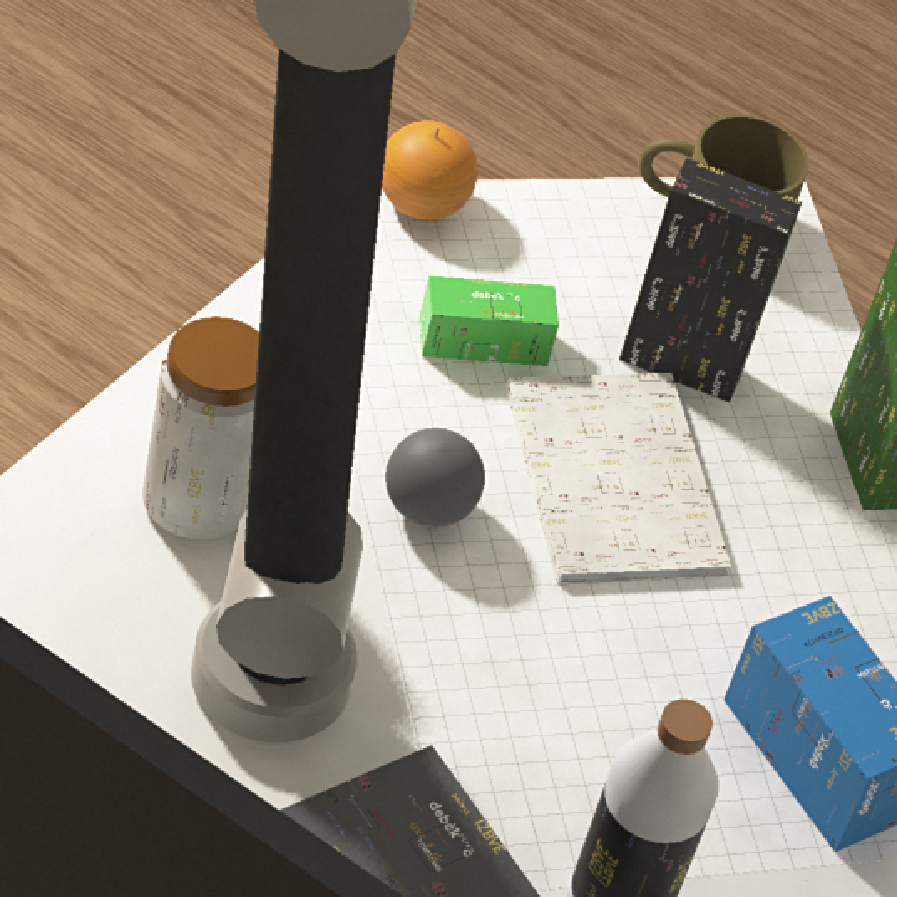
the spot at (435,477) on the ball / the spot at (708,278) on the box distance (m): 0.25
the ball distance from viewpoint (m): 2.05
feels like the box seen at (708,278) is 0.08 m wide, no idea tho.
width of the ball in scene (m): 0.07
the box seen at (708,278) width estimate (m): 0.09
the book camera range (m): 2.15
